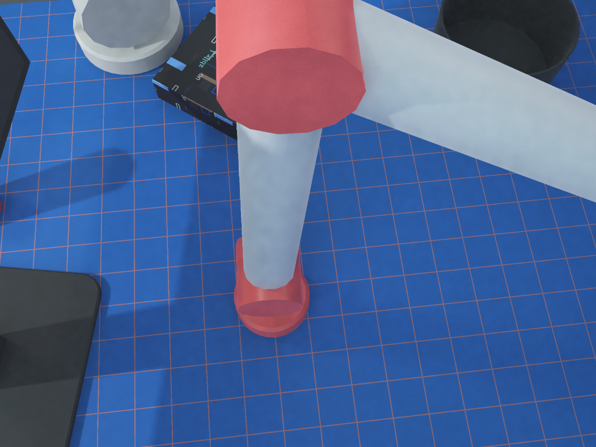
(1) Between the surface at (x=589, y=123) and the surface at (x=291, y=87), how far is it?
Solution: 16.1 centimeters
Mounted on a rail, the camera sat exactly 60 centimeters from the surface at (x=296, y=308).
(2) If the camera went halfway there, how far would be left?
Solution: 30 centimeters
